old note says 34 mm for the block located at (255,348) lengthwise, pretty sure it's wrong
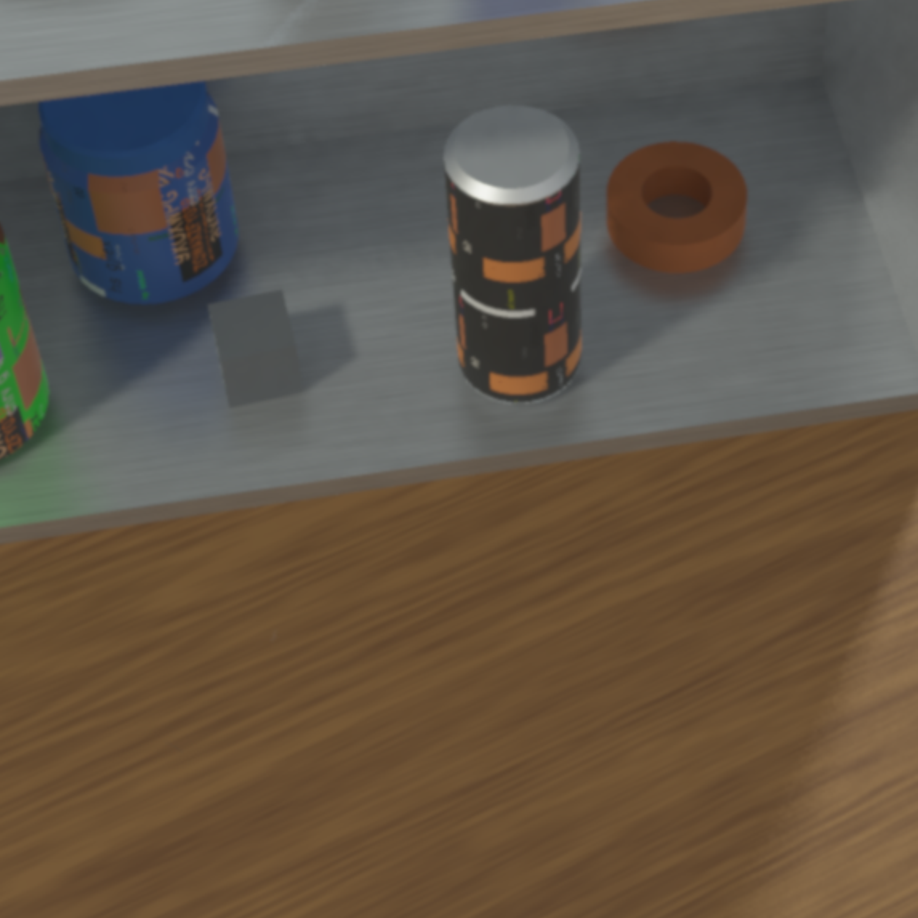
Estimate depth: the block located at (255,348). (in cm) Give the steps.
Physical size ~ 4.5 cm
Opposite edges: (245, 296), (267, 400)
Apparent size = sqrt((267 - 245)**2 + (400 - 296)**2) = 106 px
Focal length ~ 2340 px
Depth = focal length * physical size / apparent size = 2340 * 4.5 / 106 = 99.3 cm
